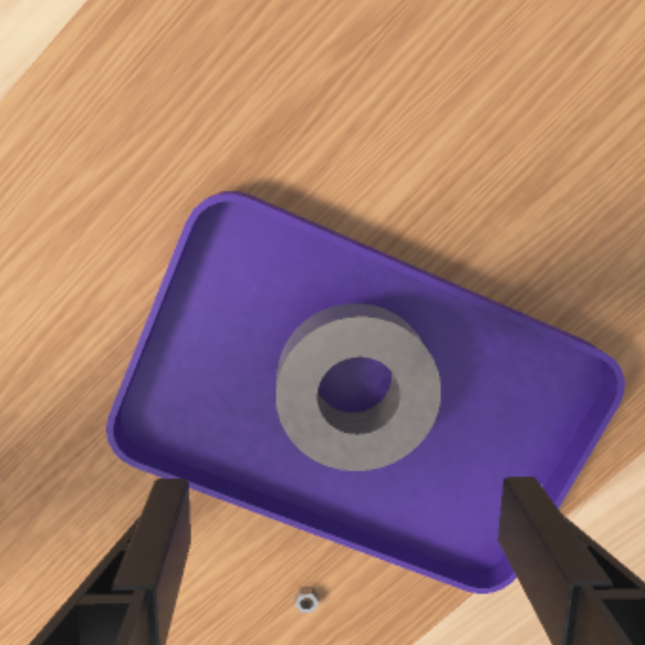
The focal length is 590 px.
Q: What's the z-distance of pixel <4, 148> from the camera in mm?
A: Roughly 216 millimetres
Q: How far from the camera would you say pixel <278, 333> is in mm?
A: Roughly 240 millimetres
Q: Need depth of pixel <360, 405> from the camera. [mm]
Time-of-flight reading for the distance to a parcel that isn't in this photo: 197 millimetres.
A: Roughly 252 millimetres
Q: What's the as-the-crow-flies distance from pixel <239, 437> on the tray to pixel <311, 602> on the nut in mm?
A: Roughly 88 millimetres
